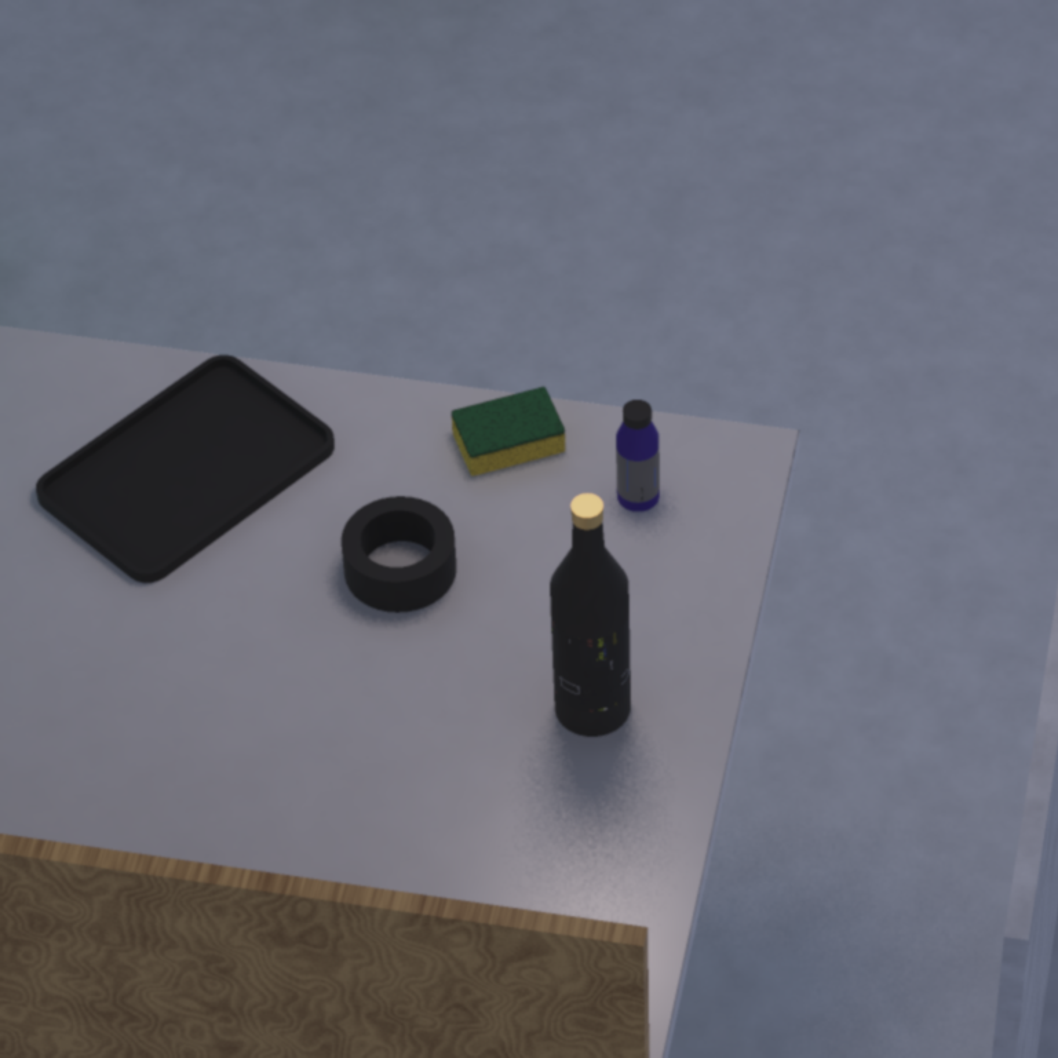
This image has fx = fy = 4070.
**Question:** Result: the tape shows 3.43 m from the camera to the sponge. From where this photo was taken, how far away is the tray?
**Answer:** Around 3.44 m.

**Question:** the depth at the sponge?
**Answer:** 3.43 m.

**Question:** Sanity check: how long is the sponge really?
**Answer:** Around 0.09 m.

